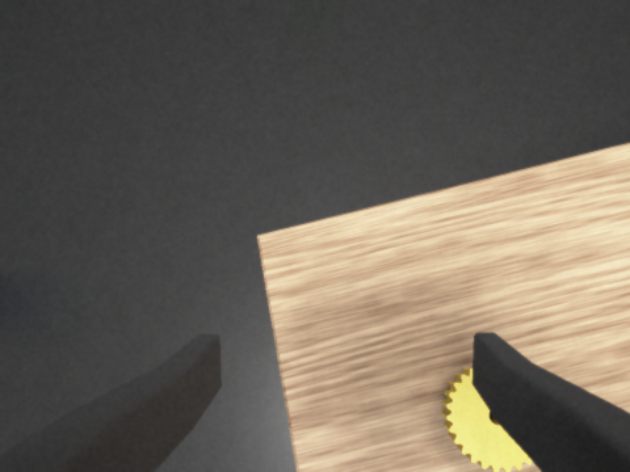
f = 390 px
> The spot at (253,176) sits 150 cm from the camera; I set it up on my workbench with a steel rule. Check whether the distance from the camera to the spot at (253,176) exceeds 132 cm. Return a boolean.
true
